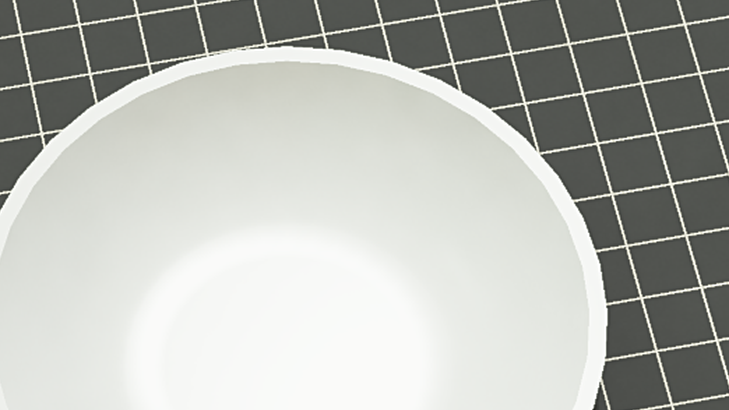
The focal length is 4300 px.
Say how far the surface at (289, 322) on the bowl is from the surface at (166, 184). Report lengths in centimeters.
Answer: 3.4 cm.
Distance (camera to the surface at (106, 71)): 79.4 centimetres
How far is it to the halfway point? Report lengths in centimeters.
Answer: 39.7 cm.
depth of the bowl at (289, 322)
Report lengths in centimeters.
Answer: 76.3 cm.
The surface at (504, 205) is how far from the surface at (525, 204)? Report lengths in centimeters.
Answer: 0.5 cm.
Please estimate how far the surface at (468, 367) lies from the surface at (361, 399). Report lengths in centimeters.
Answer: 2 cm.
